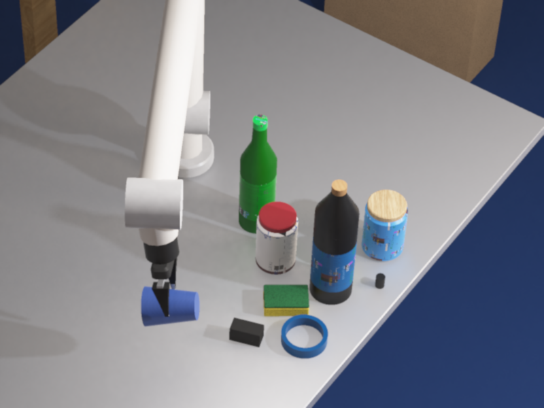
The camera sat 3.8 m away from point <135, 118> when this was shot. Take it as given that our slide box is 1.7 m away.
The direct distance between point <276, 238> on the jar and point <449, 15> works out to 1.6 m.
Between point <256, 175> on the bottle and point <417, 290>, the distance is 1.14 m.
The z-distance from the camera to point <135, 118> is 3.8 m.
